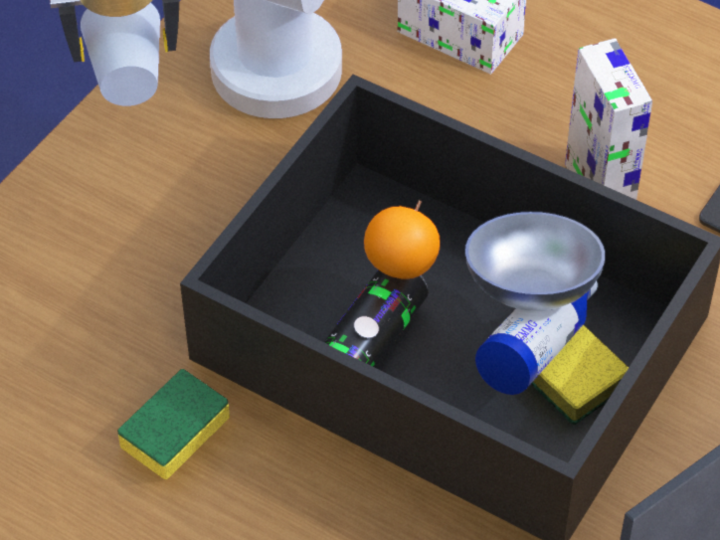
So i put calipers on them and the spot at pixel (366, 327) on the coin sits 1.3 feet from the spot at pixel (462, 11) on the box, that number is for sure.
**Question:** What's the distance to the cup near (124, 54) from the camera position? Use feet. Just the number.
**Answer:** 5.5

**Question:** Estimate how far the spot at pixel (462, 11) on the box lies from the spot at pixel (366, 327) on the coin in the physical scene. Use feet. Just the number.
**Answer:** 1.3

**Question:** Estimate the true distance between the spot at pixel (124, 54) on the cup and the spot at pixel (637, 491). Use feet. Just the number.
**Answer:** 1.9

